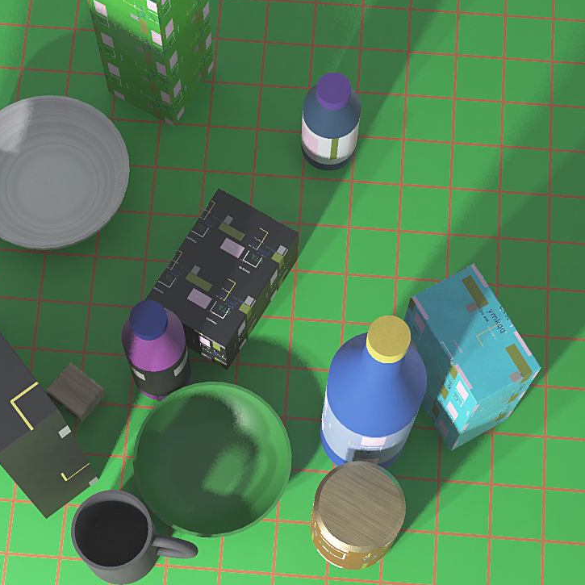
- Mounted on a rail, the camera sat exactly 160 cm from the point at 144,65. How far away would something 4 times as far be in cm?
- That would be 640 cm.
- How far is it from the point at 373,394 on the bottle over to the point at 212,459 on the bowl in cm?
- I get 30.7 cm.
